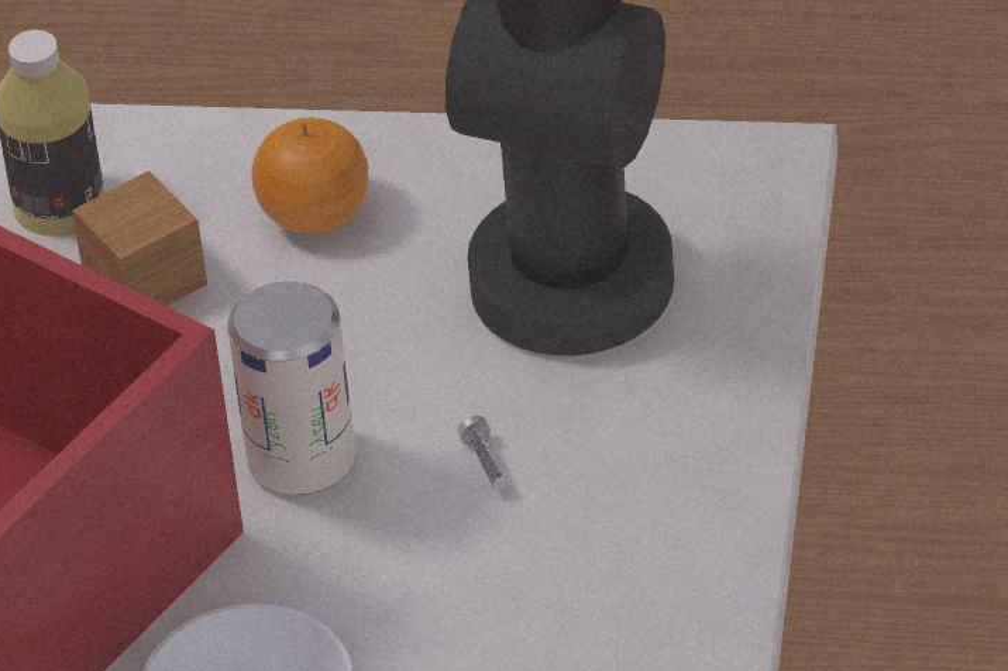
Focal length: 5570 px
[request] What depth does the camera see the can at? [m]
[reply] 3.26 metres
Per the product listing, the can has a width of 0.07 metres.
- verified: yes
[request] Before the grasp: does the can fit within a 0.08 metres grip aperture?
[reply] Yes
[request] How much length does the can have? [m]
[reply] 0.14 metres
